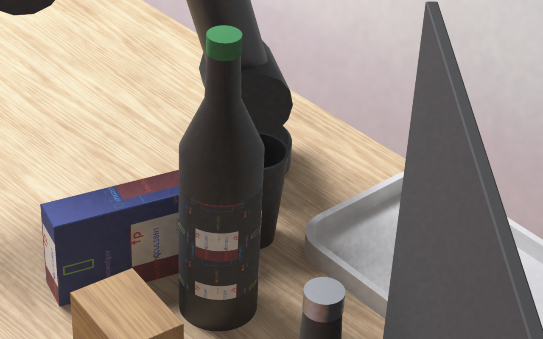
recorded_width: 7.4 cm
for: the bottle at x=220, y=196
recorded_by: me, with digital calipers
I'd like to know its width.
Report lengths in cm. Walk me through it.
Real size ≈ 7.4 cm (your figure)
Answer: 7.4 cm
